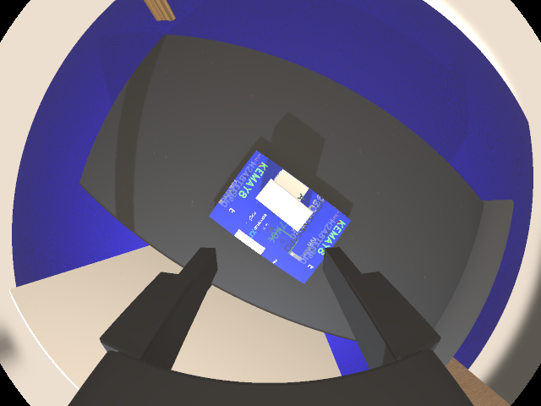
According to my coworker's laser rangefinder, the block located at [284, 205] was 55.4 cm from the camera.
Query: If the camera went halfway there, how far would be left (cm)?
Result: 27.7 cm
